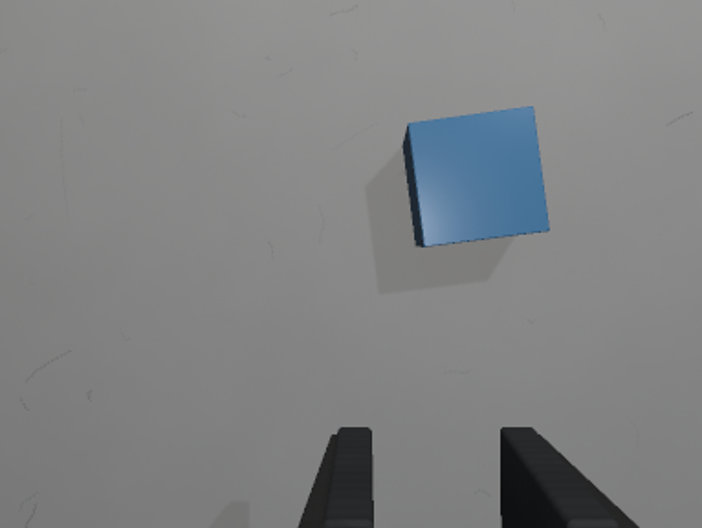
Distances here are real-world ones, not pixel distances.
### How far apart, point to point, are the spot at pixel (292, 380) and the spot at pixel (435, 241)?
My estimate is 85 millimetres.

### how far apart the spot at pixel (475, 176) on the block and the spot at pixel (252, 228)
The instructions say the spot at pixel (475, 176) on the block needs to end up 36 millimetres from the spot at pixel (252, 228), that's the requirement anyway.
Roughly 91 millimetres.

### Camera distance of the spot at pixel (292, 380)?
It's about 212 millimetres away.

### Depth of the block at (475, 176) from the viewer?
Roughly 166 millimetres from the viewpoint.

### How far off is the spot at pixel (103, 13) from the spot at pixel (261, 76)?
That's roughly 69 millimetres.

